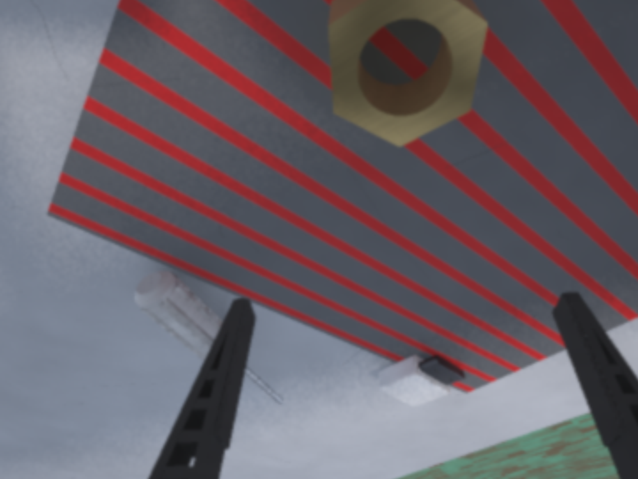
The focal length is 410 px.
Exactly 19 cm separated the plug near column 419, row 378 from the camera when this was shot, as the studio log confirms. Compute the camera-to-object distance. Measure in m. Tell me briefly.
0.19 m.
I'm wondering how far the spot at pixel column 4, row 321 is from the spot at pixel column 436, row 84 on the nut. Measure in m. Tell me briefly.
0.208 m
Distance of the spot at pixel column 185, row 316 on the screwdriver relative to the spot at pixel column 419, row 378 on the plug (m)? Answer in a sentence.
I get 0.111 m.
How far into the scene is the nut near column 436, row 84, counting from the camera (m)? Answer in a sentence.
It's 0.093 m away.
